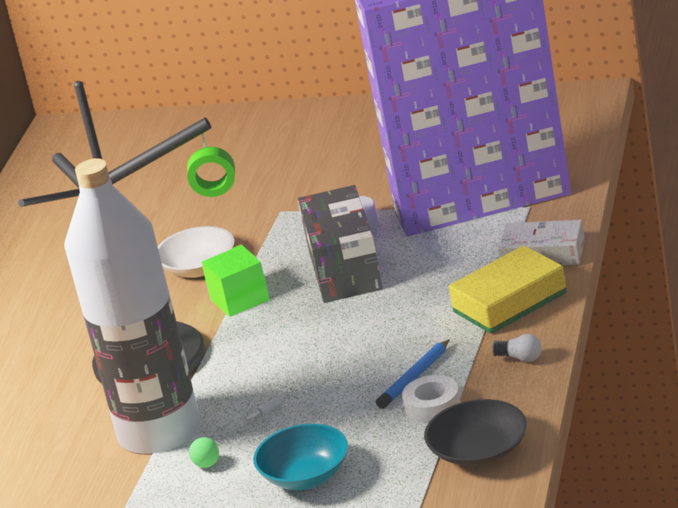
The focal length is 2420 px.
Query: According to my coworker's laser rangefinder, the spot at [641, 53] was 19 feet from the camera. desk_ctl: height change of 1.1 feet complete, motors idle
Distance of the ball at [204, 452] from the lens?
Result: about 10.1 feet
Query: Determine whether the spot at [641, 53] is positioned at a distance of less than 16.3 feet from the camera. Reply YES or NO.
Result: NO
